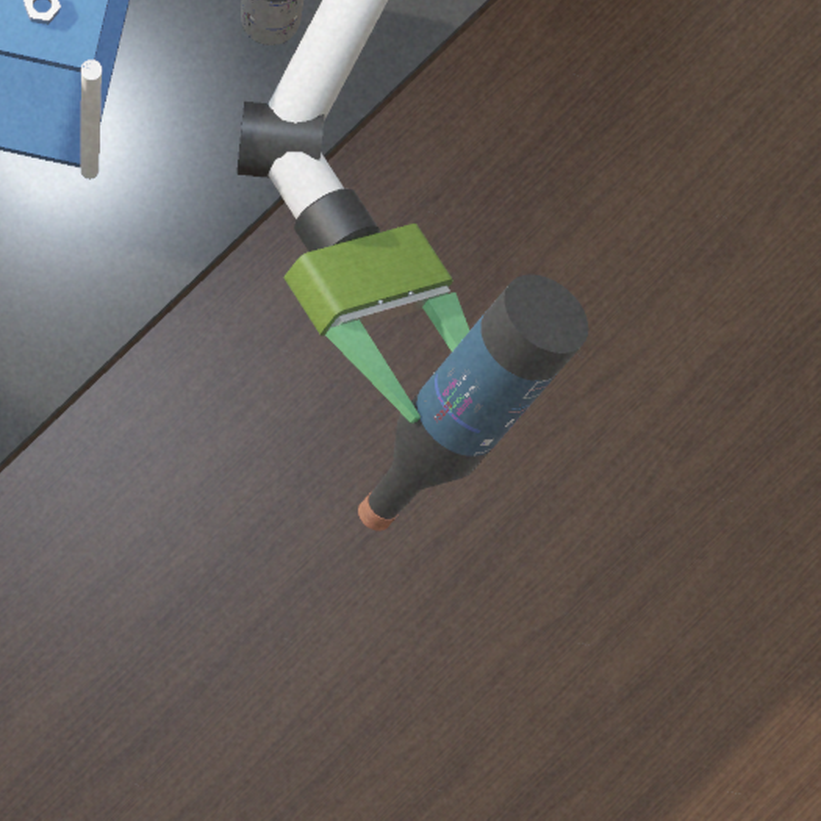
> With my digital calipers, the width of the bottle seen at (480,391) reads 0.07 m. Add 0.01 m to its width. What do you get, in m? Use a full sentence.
That comes to 0.08 m.
